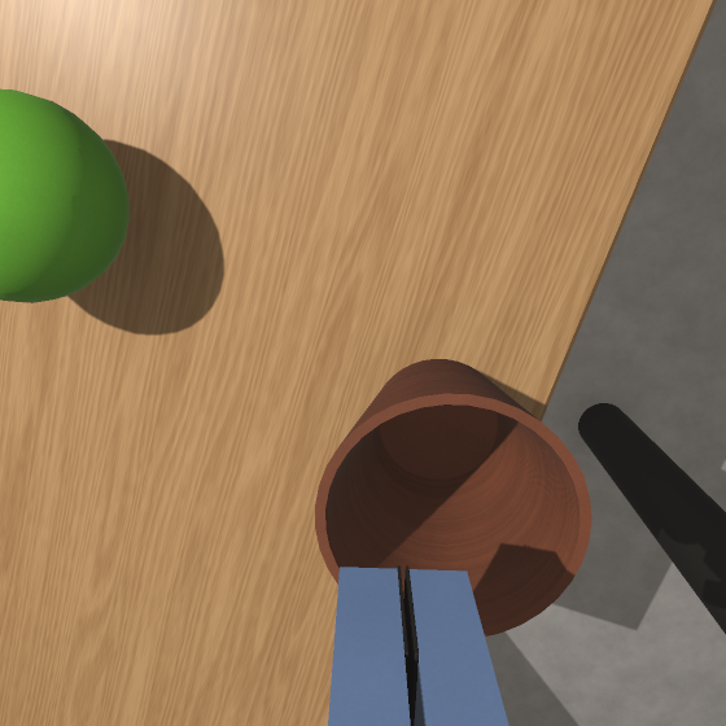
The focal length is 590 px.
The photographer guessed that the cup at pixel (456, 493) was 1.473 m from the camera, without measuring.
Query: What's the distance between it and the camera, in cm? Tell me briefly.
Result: Relative to the camera, the cup at pixel (456, 493) sits at a depth of 23cm.
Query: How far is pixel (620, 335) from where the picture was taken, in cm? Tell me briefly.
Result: Along the camera's viewing axis, pixel (620, 335) is 108.9cm out.
